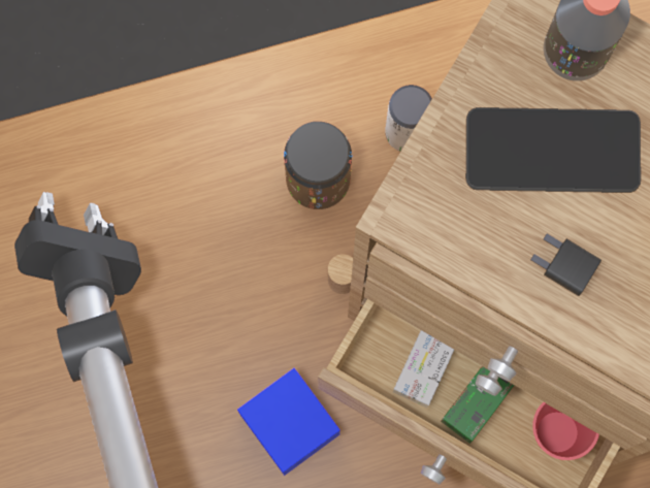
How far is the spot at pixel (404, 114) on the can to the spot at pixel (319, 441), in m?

0.39 m

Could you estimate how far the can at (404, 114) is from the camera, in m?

2.21 m

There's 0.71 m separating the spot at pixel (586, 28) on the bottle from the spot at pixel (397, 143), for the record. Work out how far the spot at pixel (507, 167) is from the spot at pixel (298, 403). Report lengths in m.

0.59 m

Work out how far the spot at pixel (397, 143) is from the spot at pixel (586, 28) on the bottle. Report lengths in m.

0.71 m

